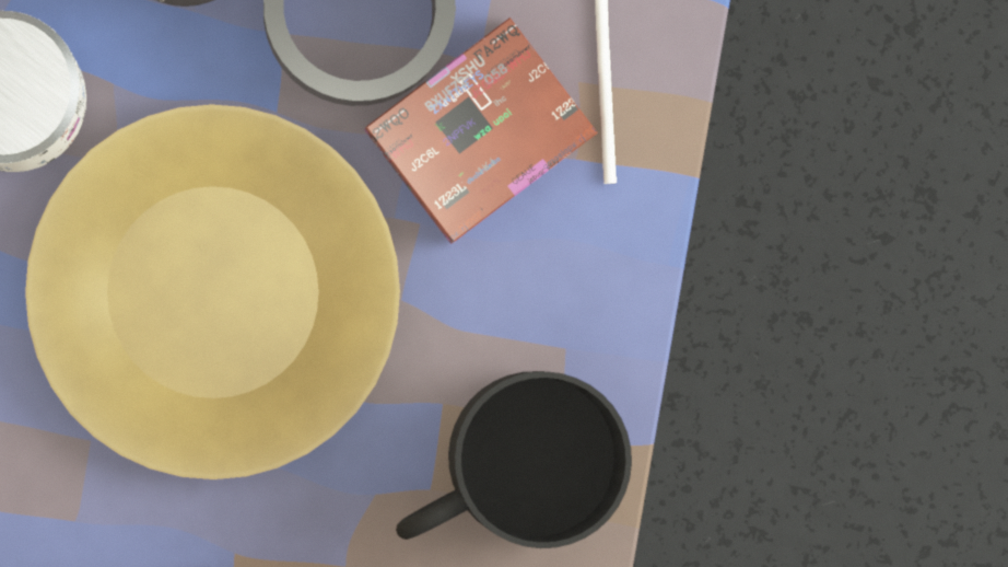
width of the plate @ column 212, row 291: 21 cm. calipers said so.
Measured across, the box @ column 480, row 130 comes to 10 cm.
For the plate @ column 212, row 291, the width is 21 cm.
